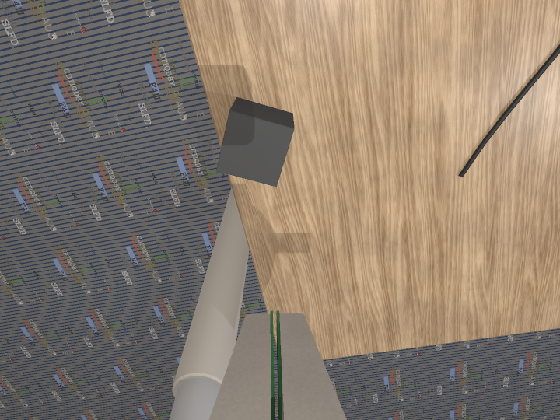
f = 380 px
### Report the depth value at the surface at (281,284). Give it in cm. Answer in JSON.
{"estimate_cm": 53.4}

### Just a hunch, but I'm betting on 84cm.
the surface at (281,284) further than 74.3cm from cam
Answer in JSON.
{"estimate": false}

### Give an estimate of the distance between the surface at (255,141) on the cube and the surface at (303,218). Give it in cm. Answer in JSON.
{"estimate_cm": 14.7}

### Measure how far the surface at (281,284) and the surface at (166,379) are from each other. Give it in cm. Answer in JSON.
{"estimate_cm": 145.9}

